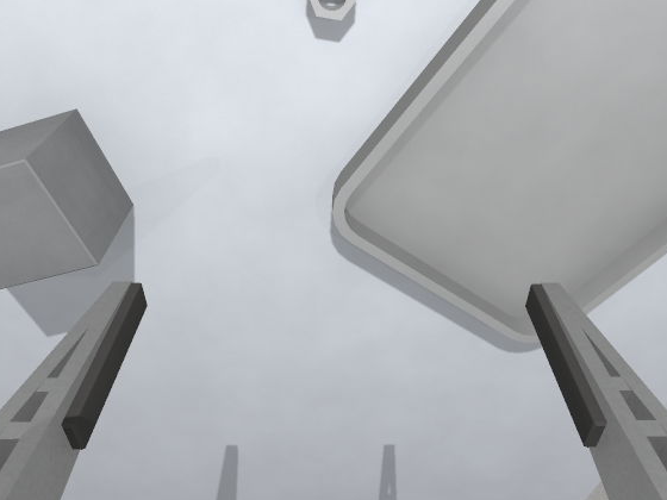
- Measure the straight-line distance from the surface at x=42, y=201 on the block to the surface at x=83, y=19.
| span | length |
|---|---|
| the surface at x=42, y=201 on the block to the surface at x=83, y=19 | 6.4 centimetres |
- 6.4 centimetres
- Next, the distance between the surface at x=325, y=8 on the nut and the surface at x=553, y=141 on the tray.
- 10.1 centimetres
